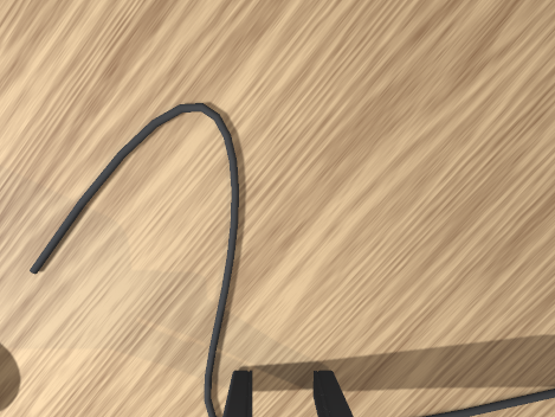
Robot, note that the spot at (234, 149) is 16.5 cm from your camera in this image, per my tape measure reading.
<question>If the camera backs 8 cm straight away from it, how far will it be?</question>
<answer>Going by the figure you gave, it's 24.5 cm.</answer>
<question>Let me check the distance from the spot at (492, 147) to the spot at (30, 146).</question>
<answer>In the real scene, the spot at (492, 147) and the spot at (30, 146) are separated by 22 cm, point to point.</answer>
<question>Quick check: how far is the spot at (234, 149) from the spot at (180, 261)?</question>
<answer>From the spot at (234, 149) to the spot at (180, 261) it is 6.1 cm.</answer>
